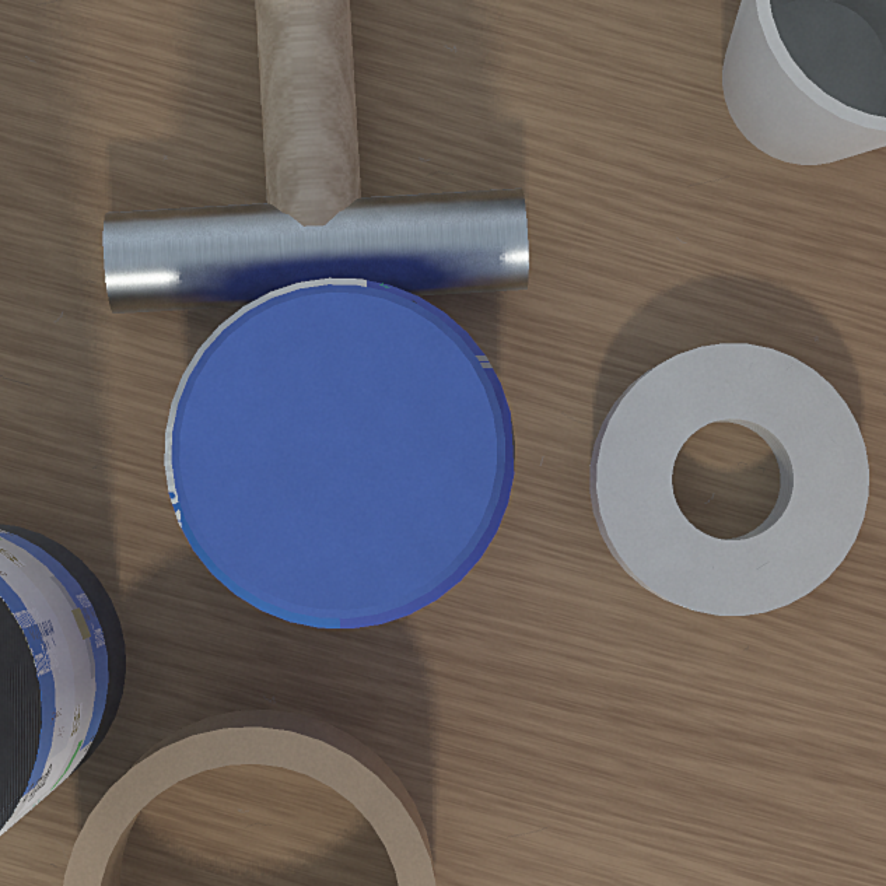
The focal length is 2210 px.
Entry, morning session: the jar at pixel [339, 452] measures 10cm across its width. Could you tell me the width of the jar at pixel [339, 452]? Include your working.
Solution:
Real size = 10.0 cm (as stated)
No estimate is needed, so the answer is 10.0 cm.
